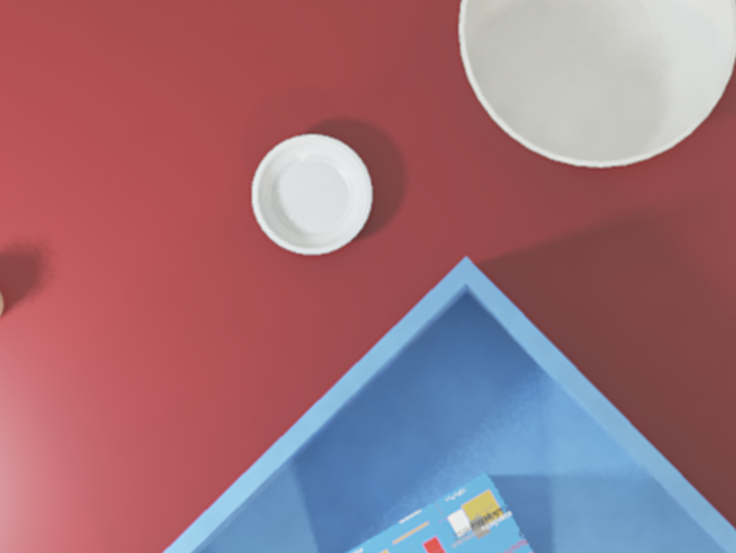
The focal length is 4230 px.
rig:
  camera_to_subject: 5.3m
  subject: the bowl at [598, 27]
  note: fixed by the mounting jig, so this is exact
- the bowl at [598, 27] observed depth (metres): 5.3
